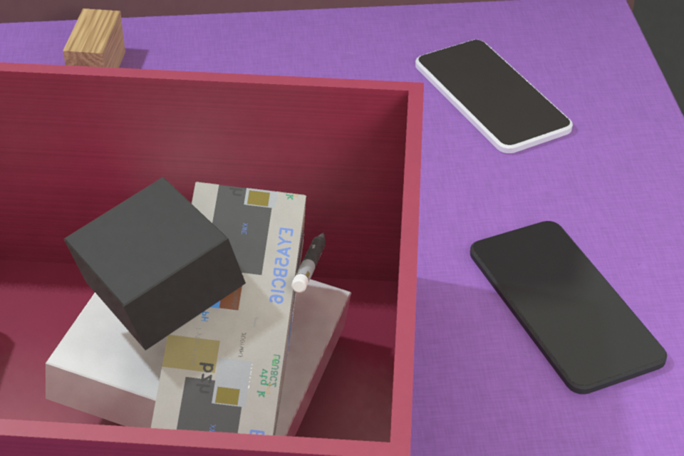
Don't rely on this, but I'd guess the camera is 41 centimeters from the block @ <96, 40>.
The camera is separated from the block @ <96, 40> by 108 centimeters.
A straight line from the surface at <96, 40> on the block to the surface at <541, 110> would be 38 centimeters long.
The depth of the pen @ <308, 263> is 77 centimeters.
